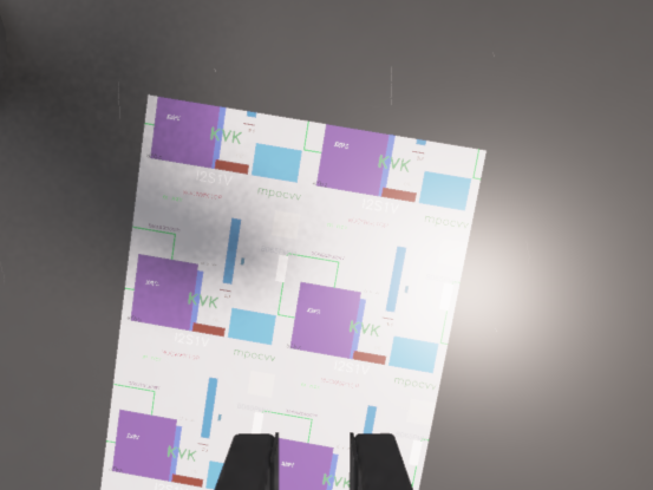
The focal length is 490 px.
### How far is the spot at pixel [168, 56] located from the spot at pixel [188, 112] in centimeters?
3.6 cm.

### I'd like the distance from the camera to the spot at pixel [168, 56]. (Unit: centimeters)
30.5 cm.

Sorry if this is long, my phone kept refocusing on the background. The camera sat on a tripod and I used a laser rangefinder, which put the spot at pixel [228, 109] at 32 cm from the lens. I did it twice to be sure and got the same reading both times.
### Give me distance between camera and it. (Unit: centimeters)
32 cm.

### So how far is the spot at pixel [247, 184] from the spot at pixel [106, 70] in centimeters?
11.6 cm.

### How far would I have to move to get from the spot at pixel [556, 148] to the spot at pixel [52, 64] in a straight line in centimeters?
32.8 cm.

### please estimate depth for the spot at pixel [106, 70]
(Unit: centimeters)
32.2 cm.

